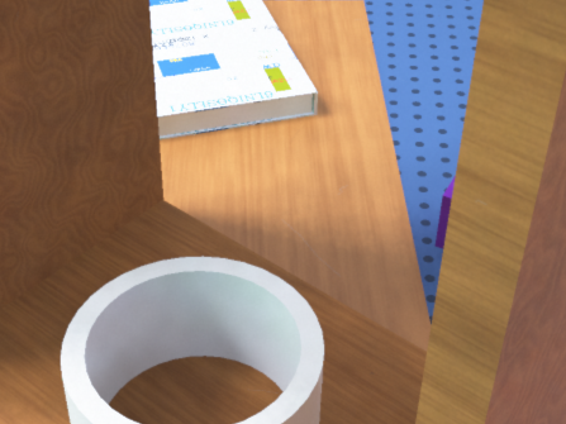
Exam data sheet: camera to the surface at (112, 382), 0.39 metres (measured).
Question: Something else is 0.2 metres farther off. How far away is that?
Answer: 0.59 metres

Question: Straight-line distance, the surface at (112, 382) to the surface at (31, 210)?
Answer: 0.083 metres

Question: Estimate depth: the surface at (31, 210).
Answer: 0.419 metres

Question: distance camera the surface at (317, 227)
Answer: 0.496 metres

